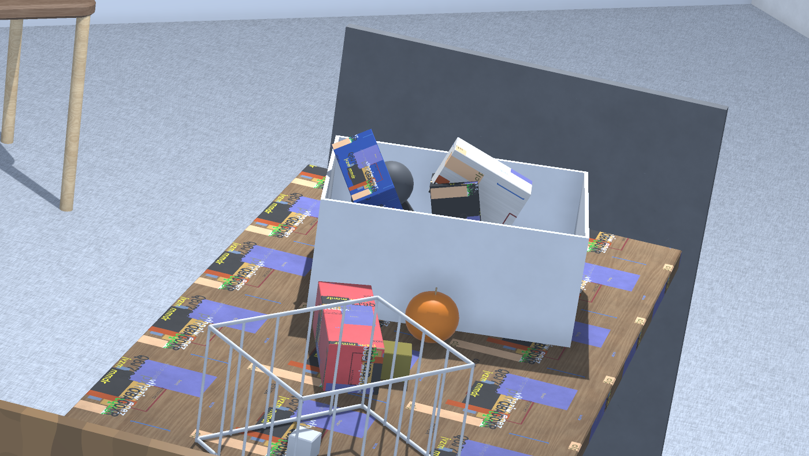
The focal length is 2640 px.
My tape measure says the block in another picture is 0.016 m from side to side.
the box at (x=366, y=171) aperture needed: 0.06 m
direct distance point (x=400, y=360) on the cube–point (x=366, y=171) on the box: 0.31 m
